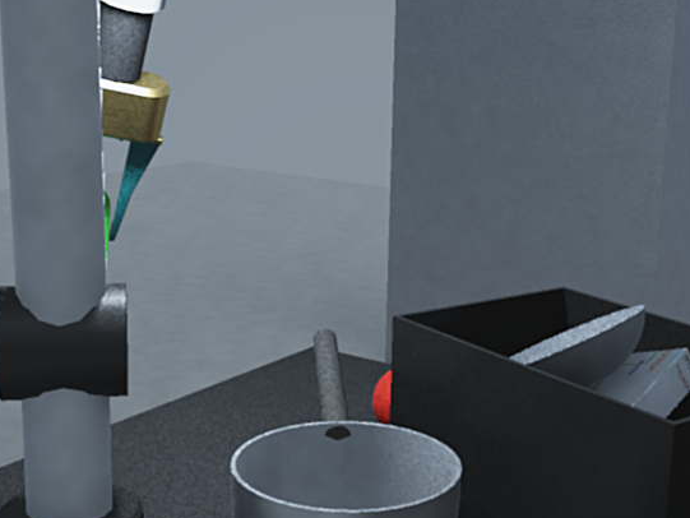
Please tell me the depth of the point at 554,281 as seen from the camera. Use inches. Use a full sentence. Relative to the camera, the point at 554,281 sits at a depth of 120.3 inches.
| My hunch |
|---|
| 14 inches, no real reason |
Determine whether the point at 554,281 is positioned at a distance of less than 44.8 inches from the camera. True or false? false
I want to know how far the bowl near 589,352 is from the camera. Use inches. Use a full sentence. The distance between the lens and the bowl near 589,352 is 34.6 inches.
